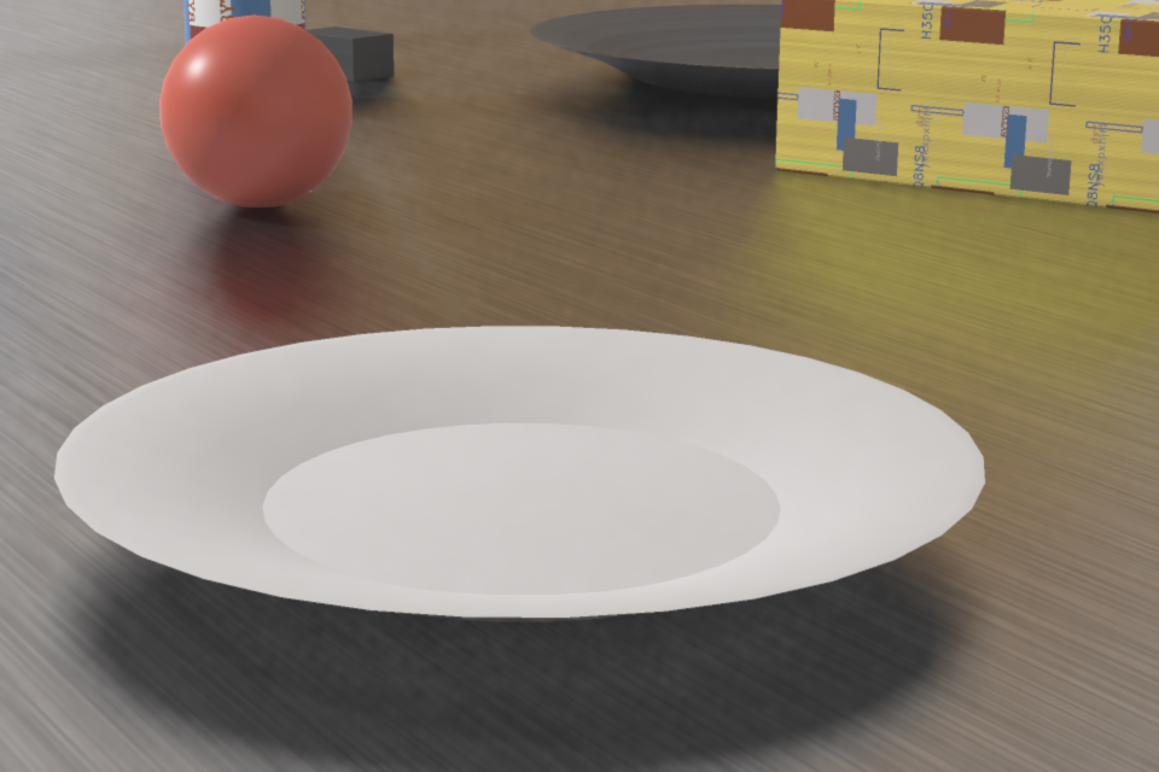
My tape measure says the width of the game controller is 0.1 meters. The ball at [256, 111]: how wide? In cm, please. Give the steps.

Depth ≈ 74.3 cm
Opposite edges: (159, 111), (351, 111)
Span in the image = 351 - 159 = 192 px
Focal length ≈ 2160 px
Physical span = depth * span in the image / focal length = 74.3 * 192 / 2160 = 6.6 cm
